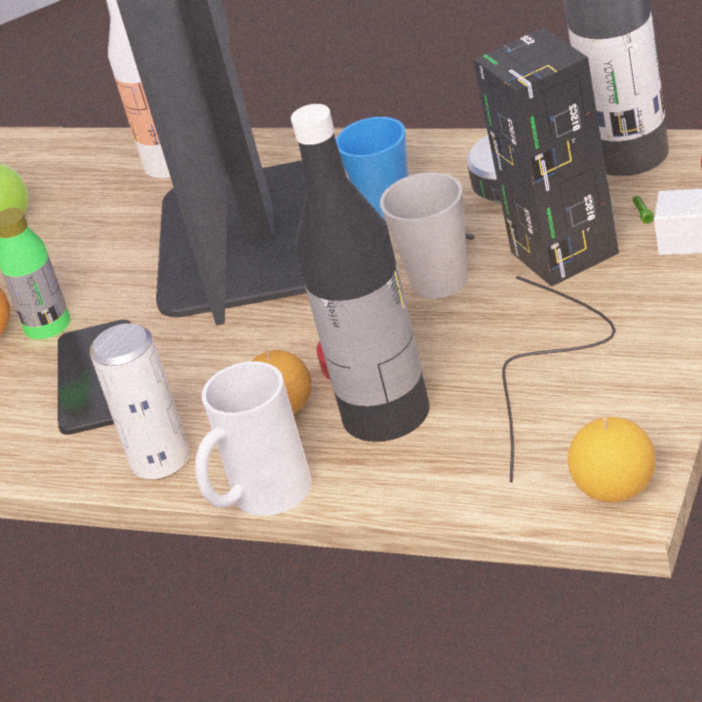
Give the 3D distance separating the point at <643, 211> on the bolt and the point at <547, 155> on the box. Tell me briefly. approx 0.16 metres
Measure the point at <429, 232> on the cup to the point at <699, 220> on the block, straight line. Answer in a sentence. It comes to 0.24 metres.
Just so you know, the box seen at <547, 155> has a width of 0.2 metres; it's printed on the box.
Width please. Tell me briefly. 0.2 metres
